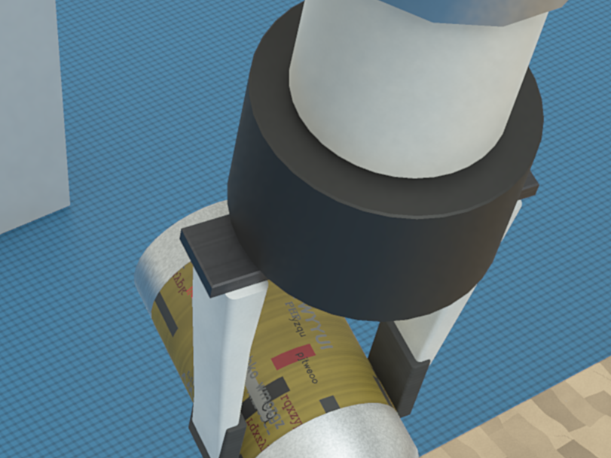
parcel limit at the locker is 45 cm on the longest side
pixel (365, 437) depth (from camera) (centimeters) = 61
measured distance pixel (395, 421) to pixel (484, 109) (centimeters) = 18
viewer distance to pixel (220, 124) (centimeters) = 244
